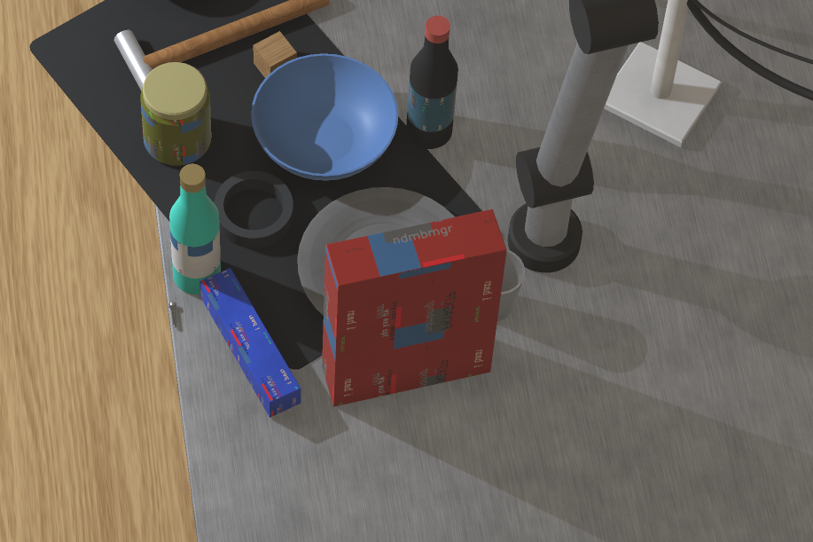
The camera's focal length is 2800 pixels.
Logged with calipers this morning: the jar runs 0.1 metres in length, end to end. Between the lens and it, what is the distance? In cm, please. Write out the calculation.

Real span ~ 10.0 cm (as stated)
Edges: (173, 62), (178, 165)
Span in the image = sqrt((178 - 173)**2 + (165 - 62)**2) = 103 px
Distance from the camera = focal length * real span / span in the image = 2800 * 10.0 / 103 = 271.8 cm
